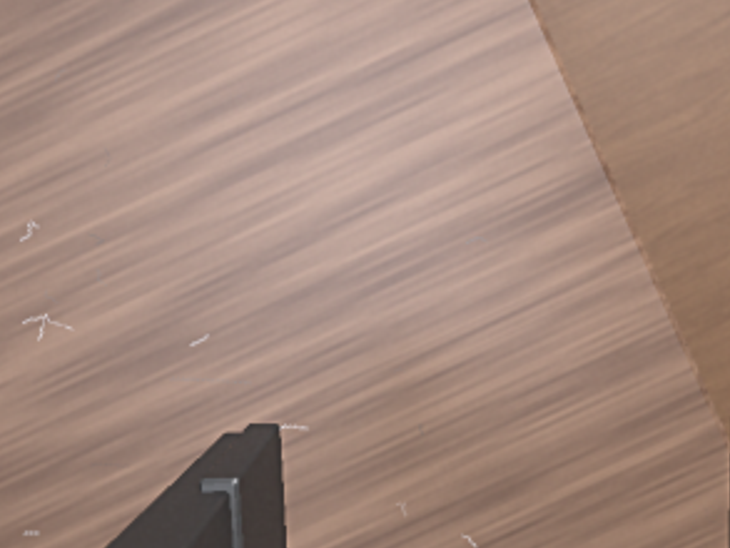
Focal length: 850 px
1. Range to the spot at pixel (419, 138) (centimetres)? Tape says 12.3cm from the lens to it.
12.3cm
